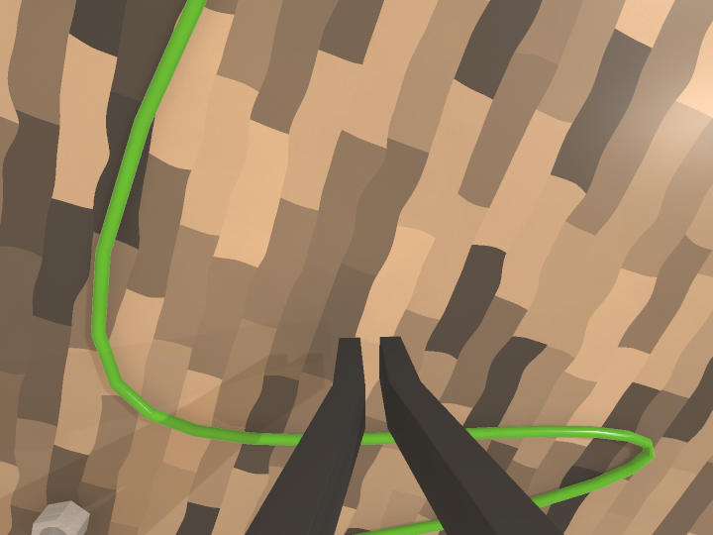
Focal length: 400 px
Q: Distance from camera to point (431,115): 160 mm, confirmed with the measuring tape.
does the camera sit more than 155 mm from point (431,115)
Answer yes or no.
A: Yes
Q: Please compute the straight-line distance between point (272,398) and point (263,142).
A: Approximately 121 mm
